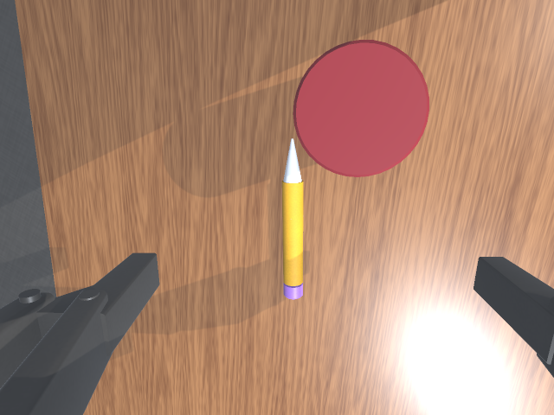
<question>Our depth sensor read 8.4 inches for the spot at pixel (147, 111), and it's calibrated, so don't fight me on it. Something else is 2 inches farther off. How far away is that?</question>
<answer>10.4 inches.</answer>
